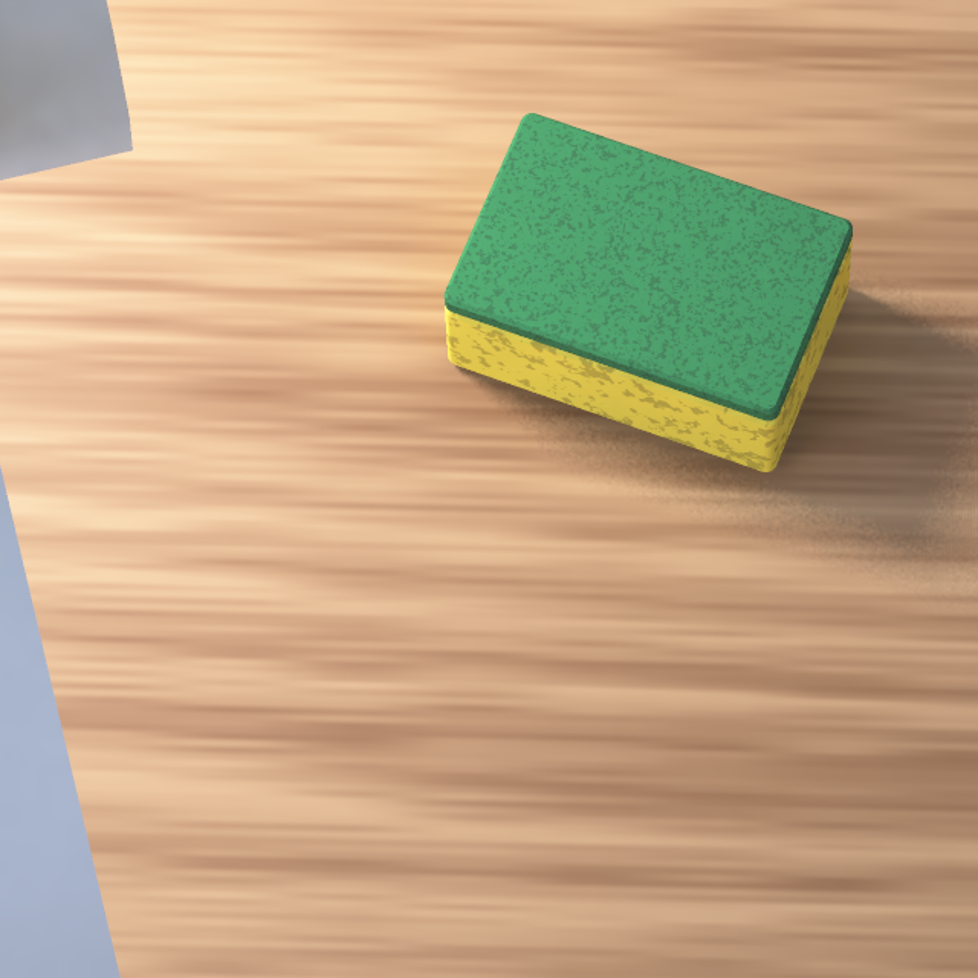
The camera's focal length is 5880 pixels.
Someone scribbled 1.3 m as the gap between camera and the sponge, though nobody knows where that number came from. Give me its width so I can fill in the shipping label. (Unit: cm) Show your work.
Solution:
Depth ≈ 145.9 cm
Edge pixels: (603, 414), (690, 166)
Size in pixels = √((690 − 603)² + (414 − 166)²) = 263 px
True size = depth × size in pixels ÷ focal length = 145.9 × 263 ÷ 5880 = 6.5 cm
